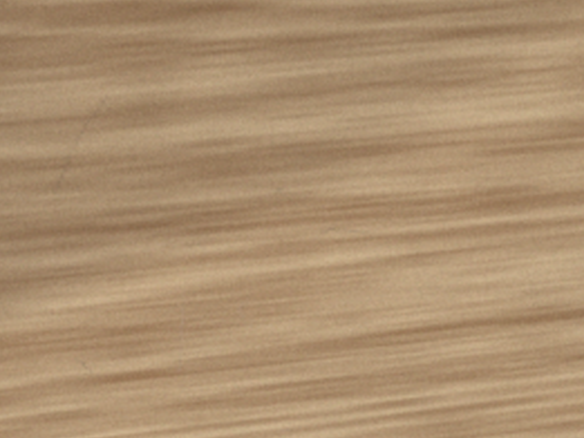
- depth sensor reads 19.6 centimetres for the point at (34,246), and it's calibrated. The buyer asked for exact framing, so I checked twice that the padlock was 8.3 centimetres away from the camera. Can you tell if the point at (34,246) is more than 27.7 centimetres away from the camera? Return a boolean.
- false
